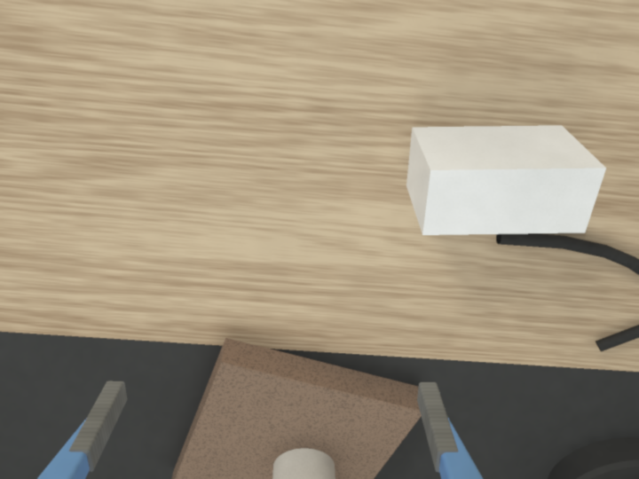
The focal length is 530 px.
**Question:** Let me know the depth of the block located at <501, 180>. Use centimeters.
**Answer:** about 20.8 centimeters

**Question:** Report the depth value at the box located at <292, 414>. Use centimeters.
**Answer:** about 32.1 centimeters

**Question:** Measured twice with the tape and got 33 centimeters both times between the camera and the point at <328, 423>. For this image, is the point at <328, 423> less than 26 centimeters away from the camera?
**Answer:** no

